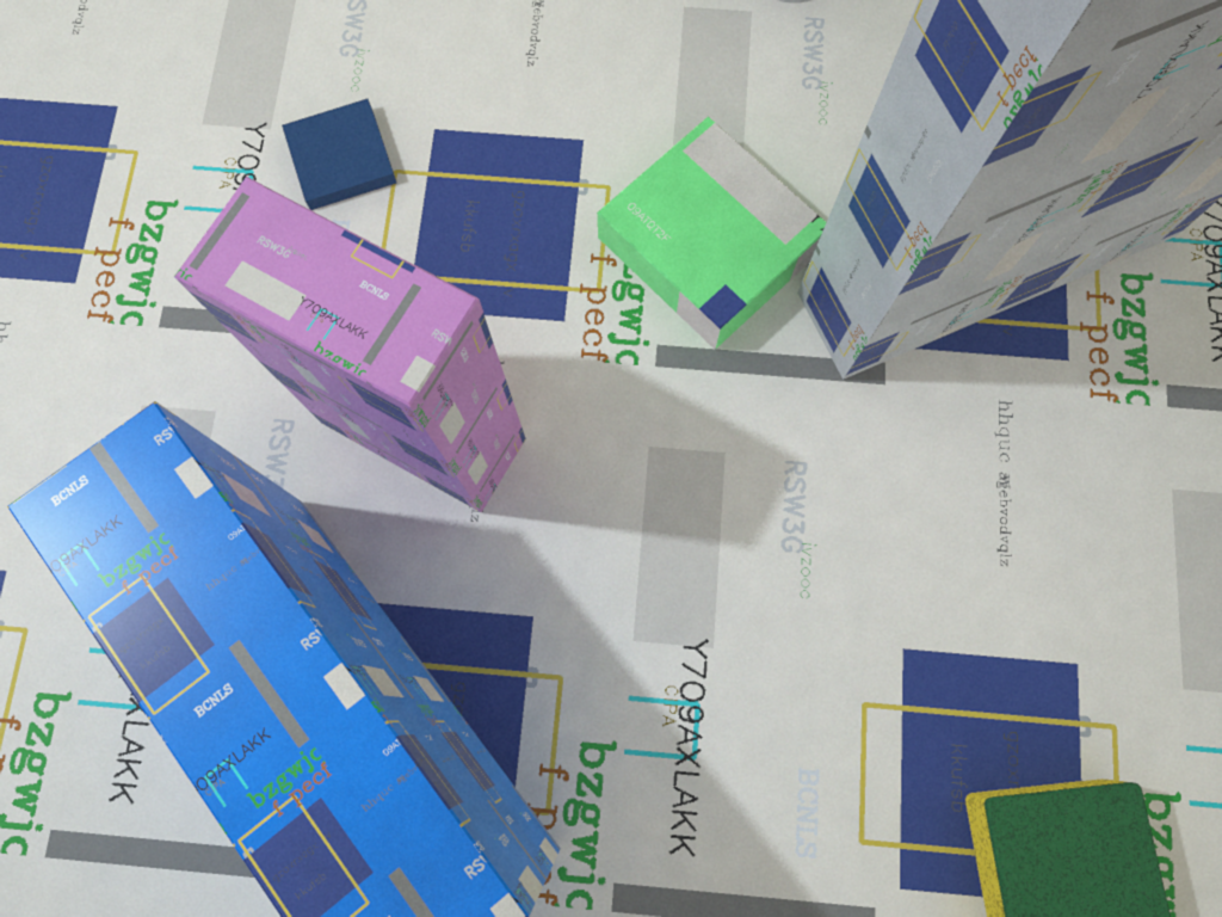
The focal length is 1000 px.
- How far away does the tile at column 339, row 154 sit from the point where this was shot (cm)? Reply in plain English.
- Estimated at 51.8 cm.
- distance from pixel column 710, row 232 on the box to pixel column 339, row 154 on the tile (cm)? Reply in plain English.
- I'd say 19.7 cm.
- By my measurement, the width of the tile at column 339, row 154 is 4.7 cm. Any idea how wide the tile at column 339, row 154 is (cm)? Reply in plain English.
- 4.7 cm wide.
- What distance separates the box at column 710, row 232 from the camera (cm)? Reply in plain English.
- It's 49 cm away.
